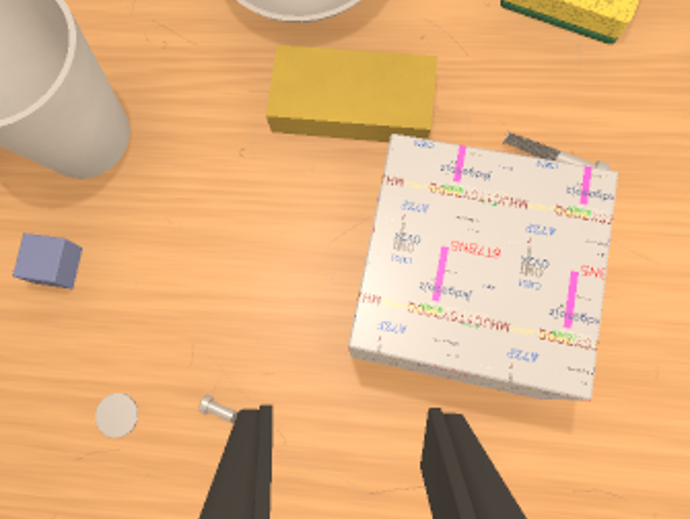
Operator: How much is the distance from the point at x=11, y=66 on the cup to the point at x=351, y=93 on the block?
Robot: approx. 17.7 cm
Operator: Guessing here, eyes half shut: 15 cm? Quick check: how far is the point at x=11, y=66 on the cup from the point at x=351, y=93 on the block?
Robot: approx. 17.7 cm
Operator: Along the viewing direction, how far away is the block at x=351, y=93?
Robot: approx. 34.1 cm
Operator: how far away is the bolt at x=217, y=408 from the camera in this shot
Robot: approx. 32.5 cm
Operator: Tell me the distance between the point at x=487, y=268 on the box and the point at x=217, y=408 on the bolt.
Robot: approx. 15.2 cm
